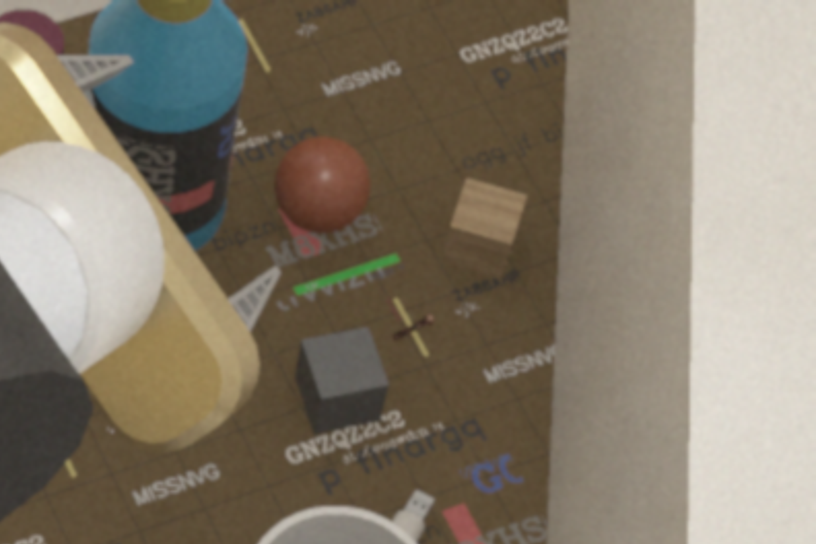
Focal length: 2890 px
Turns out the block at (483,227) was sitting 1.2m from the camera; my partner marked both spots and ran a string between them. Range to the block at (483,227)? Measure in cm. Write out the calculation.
Distance ≈ 120.0 cm (as stated)
So the depth is 120.0 cm.
